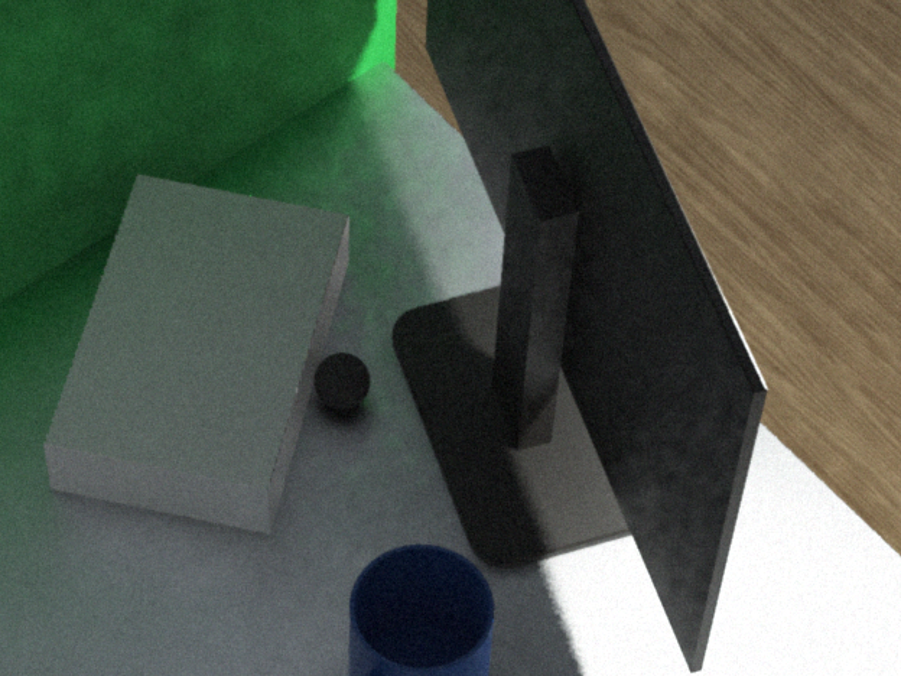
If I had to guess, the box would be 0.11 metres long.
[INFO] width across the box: 0.16 metres
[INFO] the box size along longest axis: 0.24 metres
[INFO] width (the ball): 0.04 metres
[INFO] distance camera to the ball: 1.97 metres
